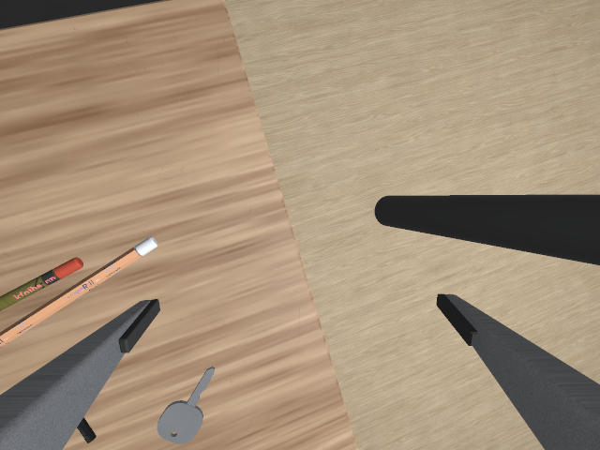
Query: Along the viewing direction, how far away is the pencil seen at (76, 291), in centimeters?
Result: 20.3
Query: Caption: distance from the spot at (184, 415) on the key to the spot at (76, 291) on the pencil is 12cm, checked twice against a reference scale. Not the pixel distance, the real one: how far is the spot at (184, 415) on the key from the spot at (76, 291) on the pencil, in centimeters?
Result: 12
